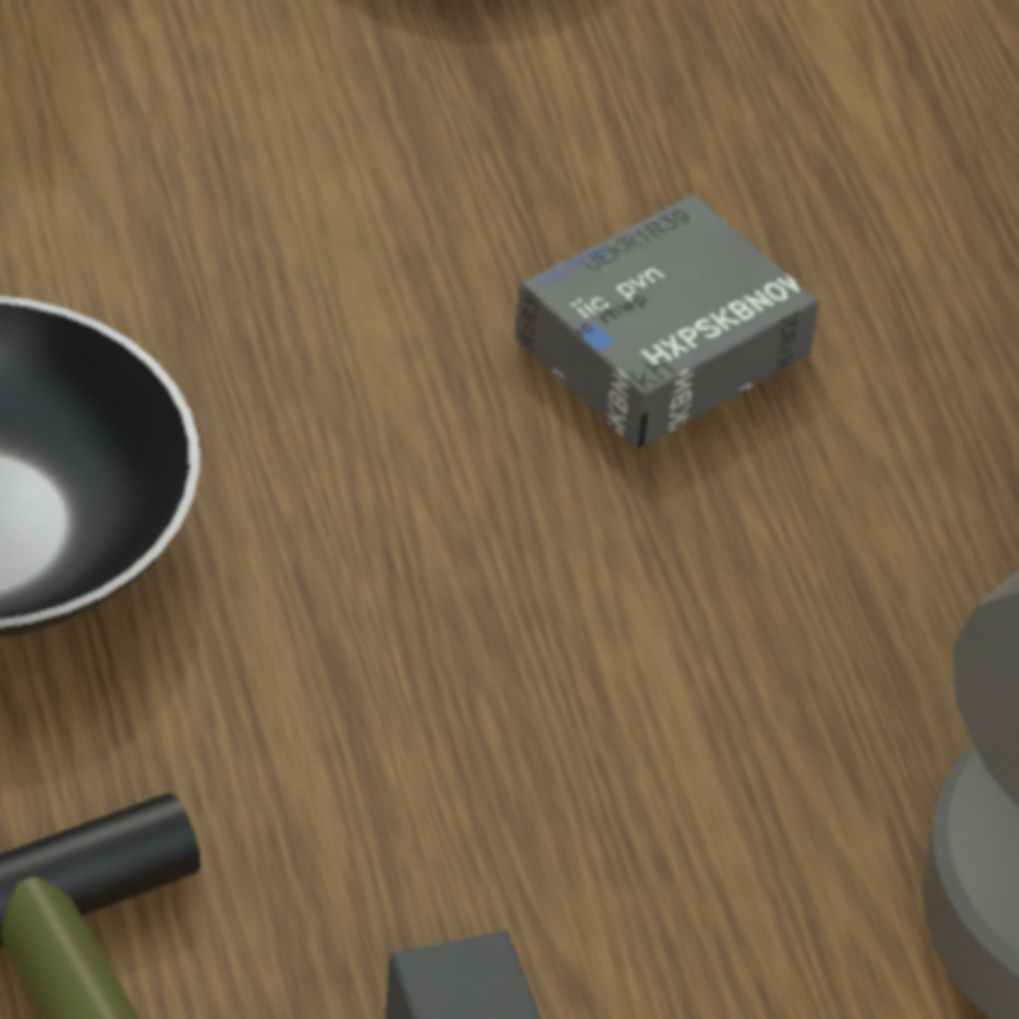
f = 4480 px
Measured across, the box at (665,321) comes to 0.08m.
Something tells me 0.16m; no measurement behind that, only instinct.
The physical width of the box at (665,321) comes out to 0.08m.
